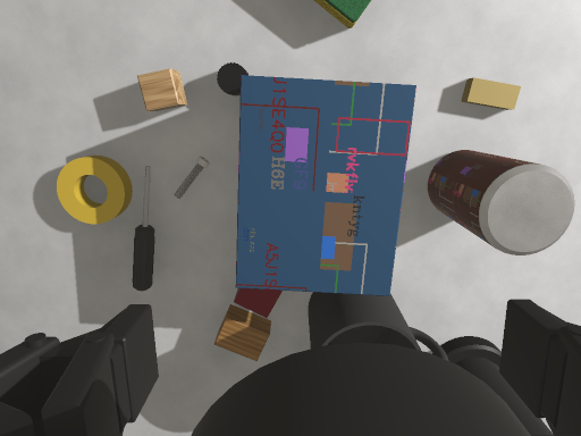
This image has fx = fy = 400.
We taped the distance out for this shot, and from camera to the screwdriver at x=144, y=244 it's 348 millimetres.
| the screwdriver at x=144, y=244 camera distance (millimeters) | 348 |
